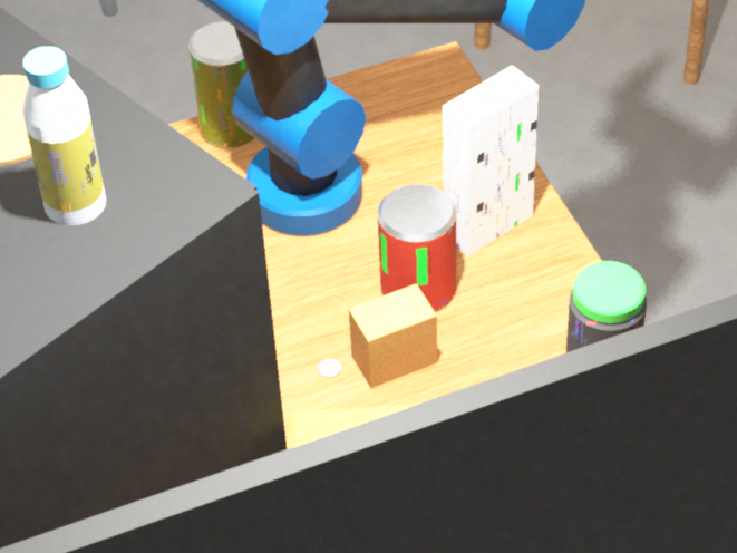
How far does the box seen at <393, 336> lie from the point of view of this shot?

1.7 metres.

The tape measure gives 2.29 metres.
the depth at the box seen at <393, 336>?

2.29 metres.

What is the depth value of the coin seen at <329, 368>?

2.37 metres.

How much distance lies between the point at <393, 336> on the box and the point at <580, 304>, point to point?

0.24 metres.

